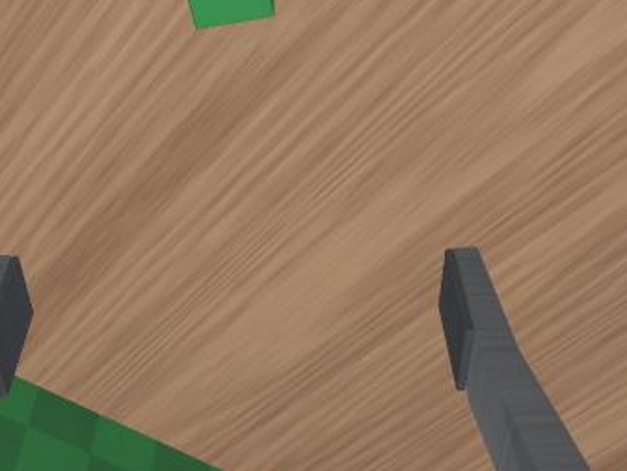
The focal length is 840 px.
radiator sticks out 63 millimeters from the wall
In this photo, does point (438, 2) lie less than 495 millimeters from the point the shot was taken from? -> Yes
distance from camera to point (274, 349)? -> Approximately 459 millimeters
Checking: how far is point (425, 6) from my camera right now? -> Approximately 324 millimeters
